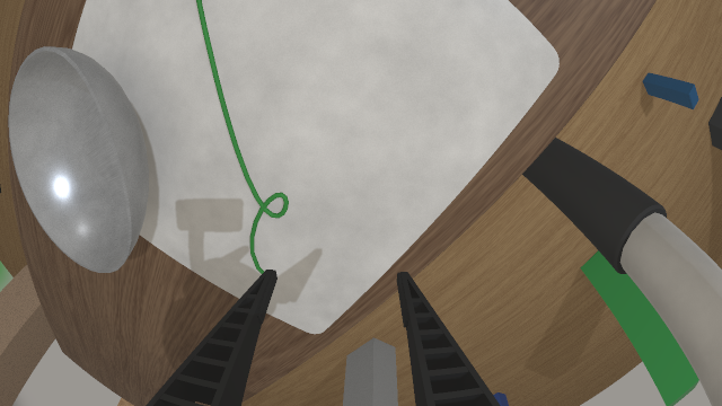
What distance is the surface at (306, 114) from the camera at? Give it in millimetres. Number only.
186

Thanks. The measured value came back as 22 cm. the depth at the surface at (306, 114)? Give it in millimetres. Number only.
220

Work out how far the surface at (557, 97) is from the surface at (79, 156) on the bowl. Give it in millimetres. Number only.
514

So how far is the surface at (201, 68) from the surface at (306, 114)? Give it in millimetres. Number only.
103

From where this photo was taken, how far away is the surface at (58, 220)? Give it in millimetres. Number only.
211

